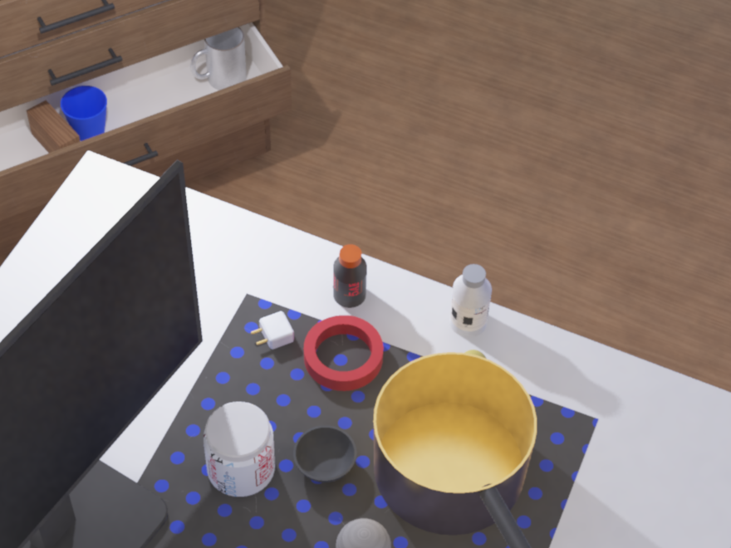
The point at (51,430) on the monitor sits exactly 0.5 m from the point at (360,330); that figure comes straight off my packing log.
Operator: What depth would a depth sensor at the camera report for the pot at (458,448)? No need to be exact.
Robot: 2 m.
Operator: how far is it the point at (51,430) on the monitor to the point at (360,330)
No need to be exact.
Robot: I get 0.5 m.
